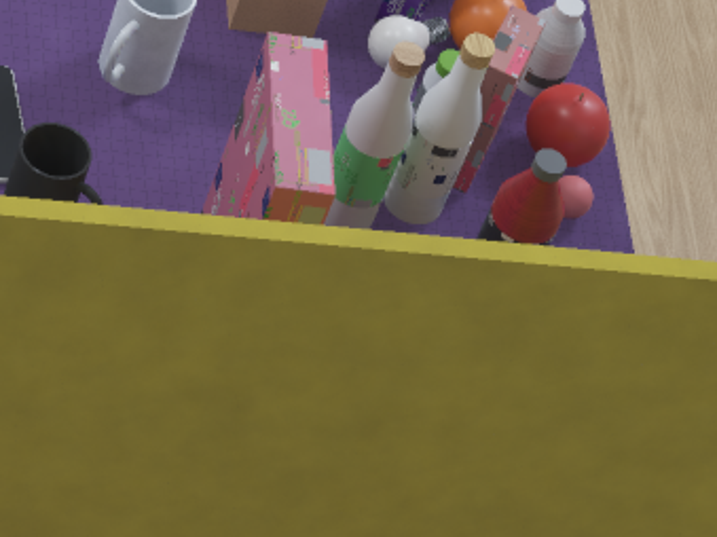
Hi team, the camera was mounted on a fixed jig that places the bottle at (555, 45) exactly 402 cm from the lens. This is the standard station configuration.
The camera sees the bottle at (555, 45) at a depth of 402 cm.
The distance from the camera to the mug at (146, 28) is 386 cm.
